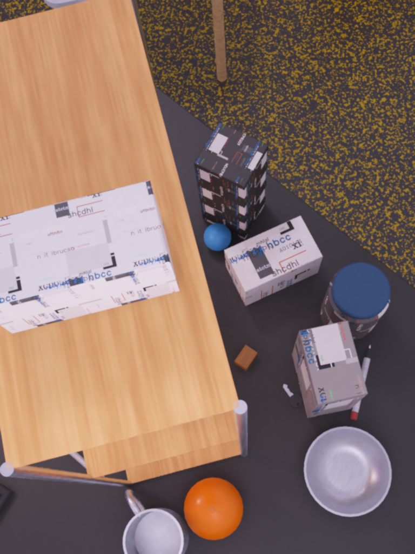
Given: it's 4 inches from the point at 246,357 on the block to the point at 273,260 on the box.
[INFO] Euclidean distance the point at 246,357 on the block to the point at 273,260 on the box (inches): 4
